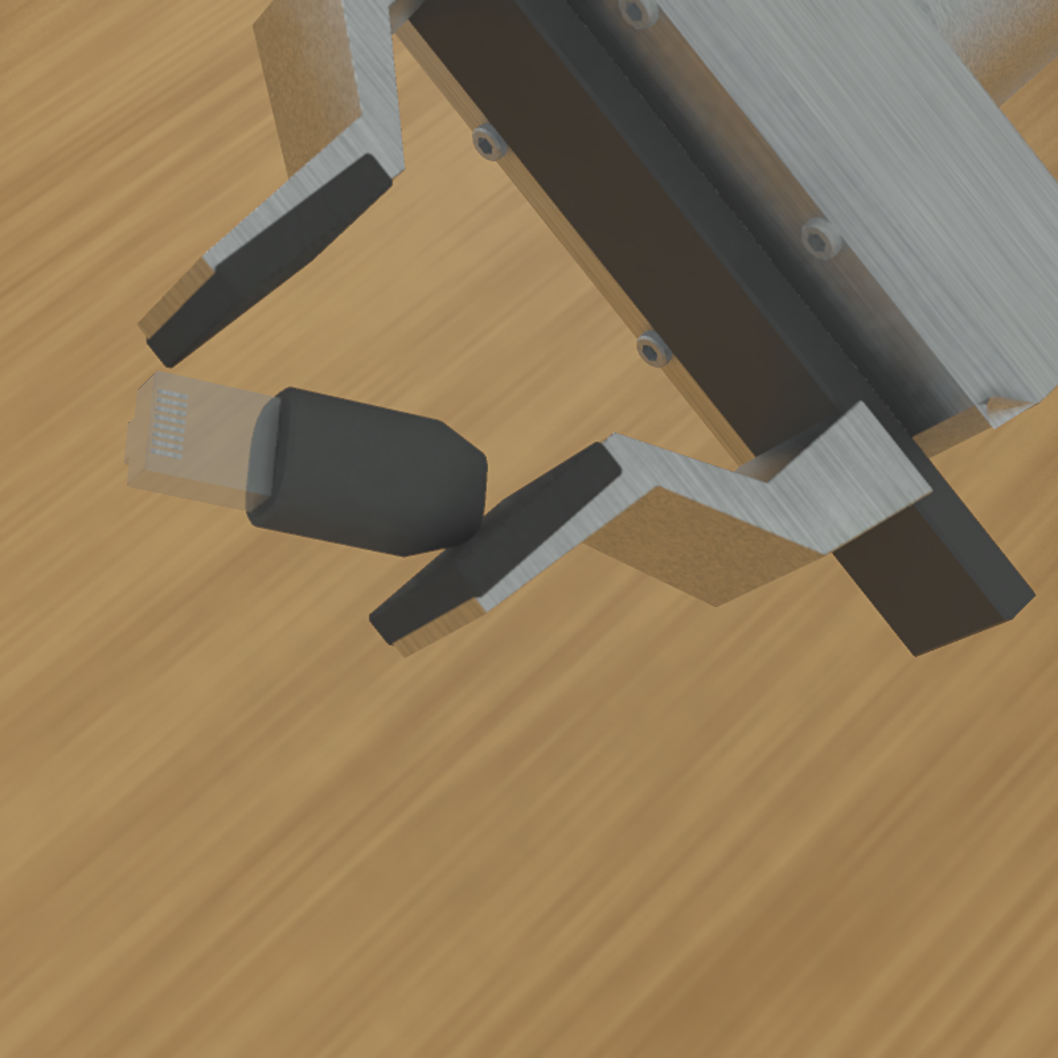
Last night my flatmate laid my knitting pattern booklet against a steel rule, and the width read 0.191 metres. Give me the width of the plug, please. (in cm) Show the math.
Depth ~ 30.7 cm
Endpoints: (292, 533), (321, 394)
Size in the image = sqrt((321 - 292)**2 + (533 - 394)**2) = 142 px
Focal length ~ 2770 px
Physical size = depth * size in the image / focal length = 30.7 * 142 / 2770 = 1.6 cm
